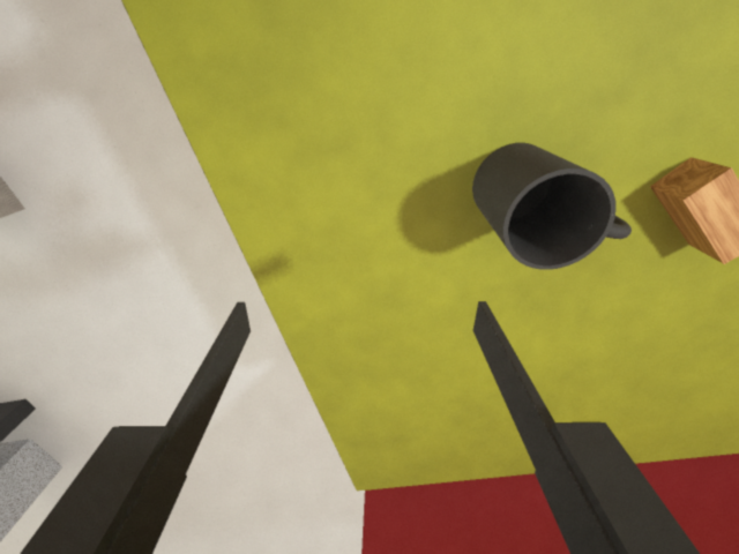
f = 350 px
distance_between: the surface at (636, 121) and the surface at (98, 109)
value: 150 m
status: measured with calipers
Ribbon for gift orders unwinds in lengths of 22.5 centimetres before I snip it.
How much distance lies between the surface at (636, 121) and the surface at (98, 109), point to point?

That 150 m doesn't fit this picture. I'd estimate 146.5 centimetres.

